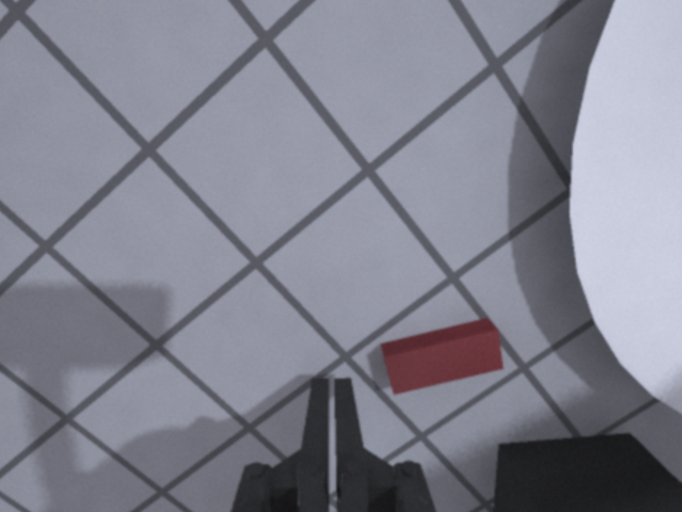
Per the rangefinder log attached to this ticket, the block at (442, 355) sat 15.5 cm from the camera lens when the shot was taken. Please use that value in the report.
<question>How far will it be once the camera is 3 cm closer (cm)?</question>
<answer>12.5 cm</answer>
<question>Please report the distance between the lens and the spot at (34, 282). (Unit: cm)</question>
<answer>~14.6 cm</answer>
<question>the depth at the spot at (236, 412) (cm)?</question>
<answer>~16.9 cm</answer>
